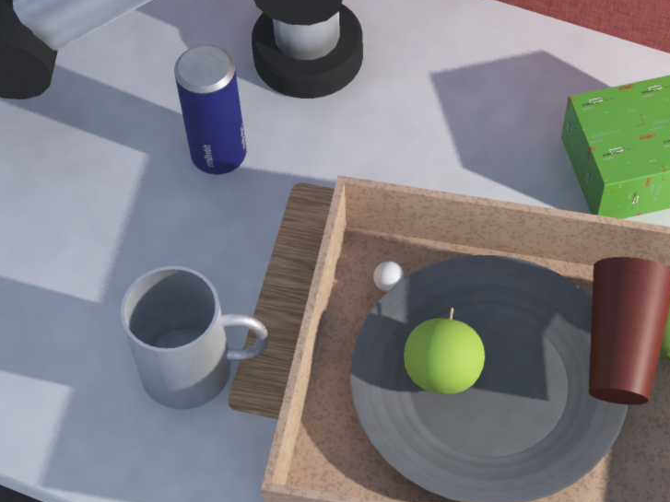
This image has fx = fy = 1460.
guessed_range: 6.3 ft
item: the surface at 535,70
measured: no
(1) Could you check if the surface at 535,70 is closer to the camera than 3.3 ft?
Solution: No
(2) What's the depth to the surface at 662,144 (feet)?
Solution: Roughly 4.3 ft
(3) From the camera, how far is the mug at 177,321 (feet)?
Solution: Roughly 4.2 ft
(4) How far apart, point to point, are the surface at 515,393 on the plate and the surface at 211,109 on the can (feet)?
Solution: Roughly 1.2 ft
